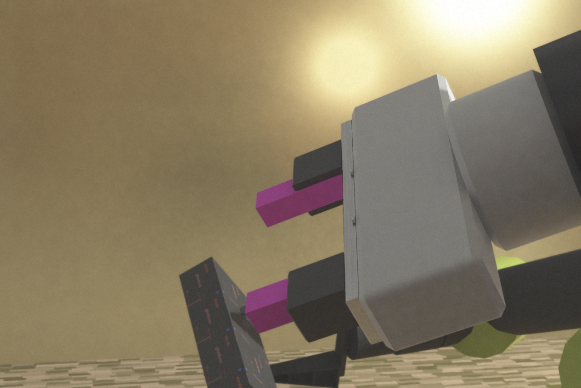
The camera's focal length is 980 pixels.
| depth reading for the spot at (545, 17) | 376.9 centimeters |
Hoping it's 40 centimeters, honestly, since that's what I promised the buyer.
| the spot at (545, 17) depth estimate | 376.9 centimeters |
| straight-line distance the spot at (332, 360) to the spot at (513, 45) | 292.8 centimeters |
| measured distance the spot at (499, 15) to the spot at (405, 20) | 36.5 centimeters |
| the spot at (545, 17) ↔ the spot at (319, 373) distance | 298.2 centimeters |
